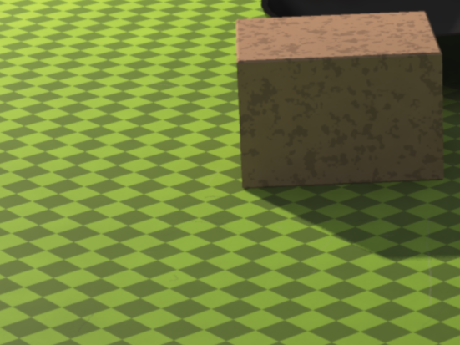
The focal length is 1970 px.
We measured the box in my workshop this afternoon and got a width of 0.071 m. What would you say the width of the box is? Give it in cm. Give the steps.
True size: about 7.1 cm (given)
Answer: 7.1 cm
